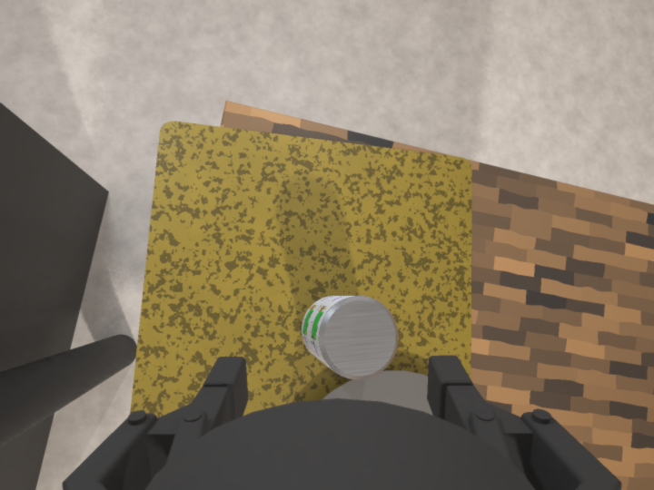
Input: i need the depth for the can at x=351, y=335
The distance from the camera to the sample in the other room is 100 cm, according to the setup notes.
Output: around 37.5 cm
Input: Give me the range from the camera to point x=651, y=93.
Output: around 163.3 cm
